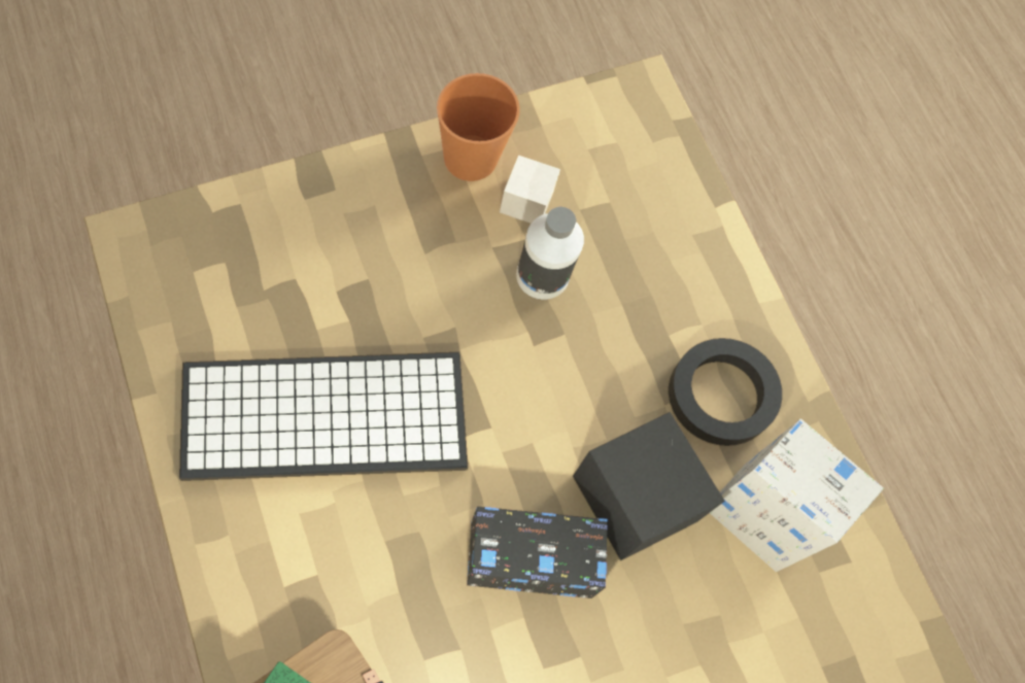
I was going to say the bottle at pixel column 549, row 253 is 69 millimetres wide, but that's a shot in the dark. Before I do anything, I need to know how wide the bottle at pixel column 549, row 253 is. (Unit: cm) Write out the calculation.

Distance from the camera ≈ 110.6 cm
Endpoints: (524, 244), (576, 261)
Apparent span = sqrt((576 - 524)^2 + (261 - 244)^2) = 55 px
Focal length ≈ 1070 px
Physical span = distance from the camera * apparent span / focal length = 110.6 * 55 / 1070 = 5.7 cm
